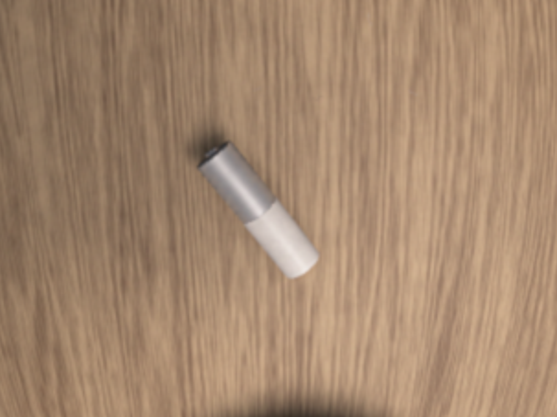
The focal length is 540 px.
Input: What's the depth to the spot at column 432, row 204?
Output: 20 cm
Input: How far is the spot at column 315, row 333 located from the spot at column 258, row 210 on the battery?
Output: 6 cm
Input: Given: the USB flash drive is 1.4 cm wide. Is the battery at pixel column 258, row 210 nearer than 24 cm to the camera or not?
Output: yep
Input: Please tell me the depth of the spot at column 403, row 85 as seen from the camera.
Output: 18 cm
